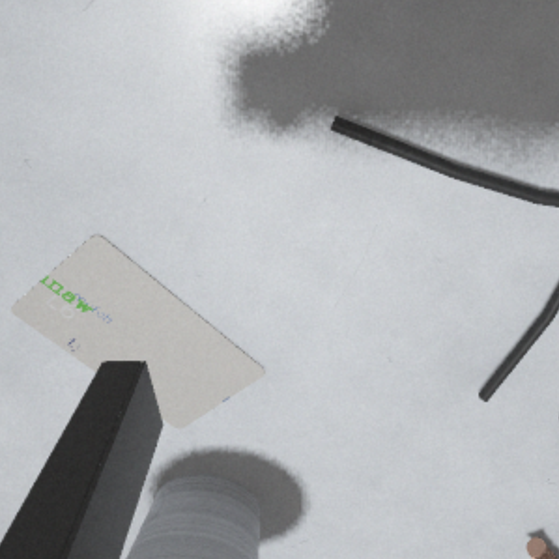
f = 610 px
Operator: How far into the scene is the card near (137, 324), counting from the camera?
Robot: 245 millimeters
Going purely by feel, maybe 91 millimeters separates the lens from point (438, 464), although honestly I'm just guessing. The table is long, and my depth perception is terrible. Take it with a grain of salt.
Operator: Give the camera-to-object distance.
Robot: 276 millimeters
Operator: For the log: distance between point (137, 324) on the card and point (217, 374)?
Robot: 38 millimeters
